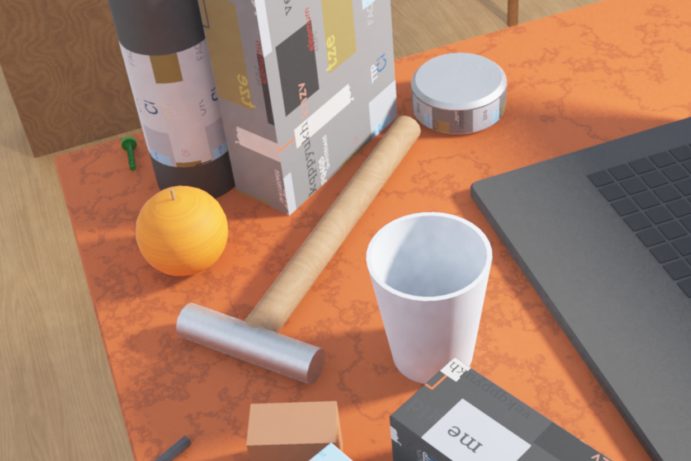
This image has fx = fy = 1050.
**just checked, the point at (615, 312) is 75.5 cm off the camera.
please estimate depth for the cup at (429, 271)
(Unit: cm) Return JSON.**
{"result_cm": 74.5}

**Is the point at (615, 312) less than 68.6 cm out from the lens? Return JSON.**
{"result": false}

